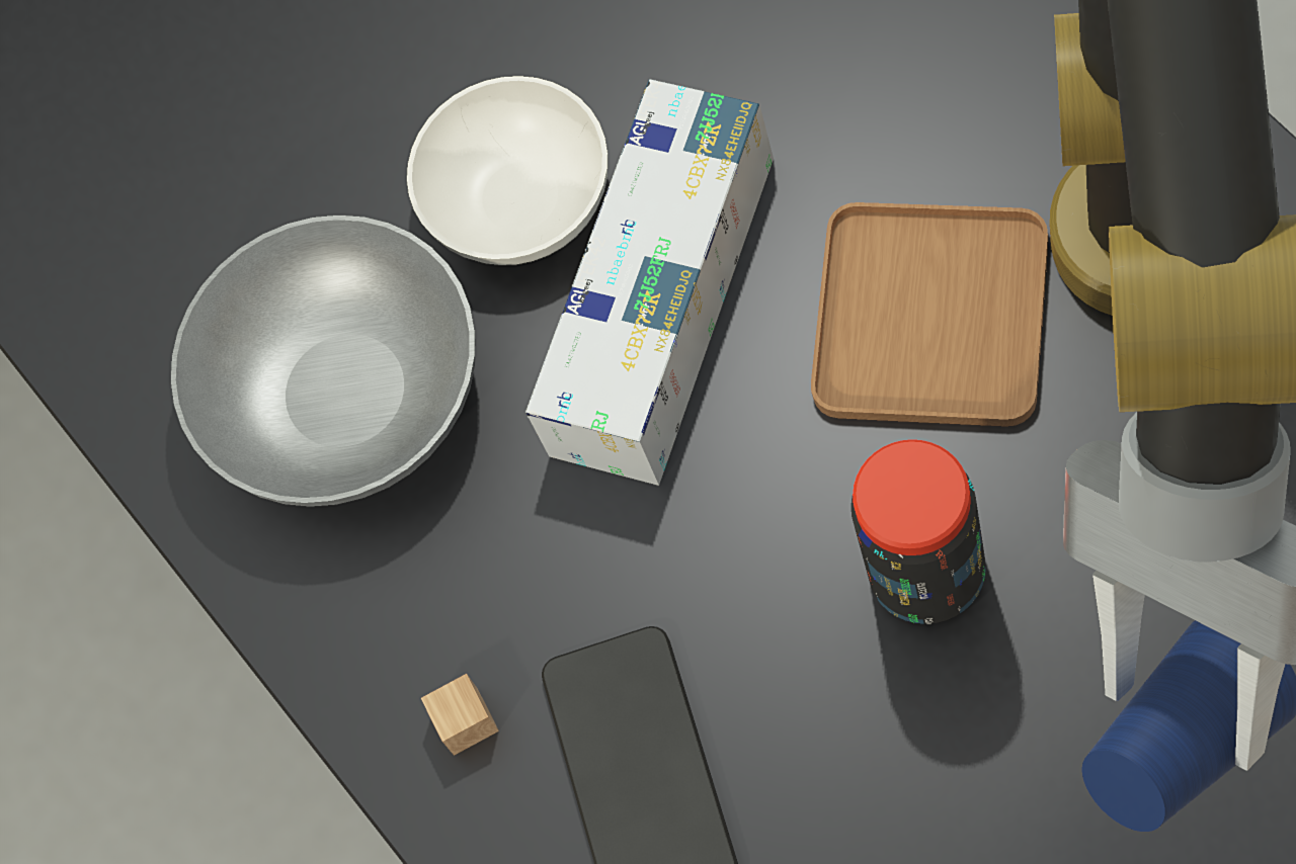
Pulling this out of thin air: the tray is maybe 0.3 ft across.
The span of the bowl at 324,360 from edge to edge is 0.6 ft.
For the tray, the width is 0.4 ft.
